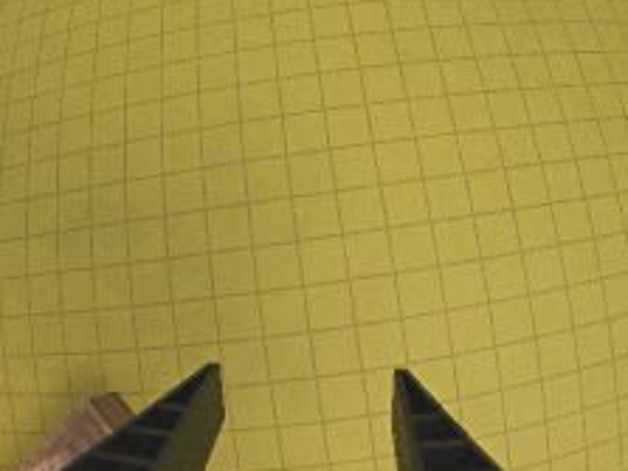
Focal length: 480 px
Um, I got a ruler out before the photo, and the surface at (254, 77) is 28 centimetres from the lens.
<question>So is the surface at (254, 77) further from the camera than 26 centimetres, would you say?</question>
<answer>yes</answer>
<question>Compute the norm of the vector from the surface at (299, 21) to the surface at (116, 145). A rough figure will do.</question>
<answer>about 14 centimetres</answer>
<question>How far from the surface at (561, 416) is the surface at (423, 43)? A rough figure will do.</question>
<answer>about 24 centimetres</answer>
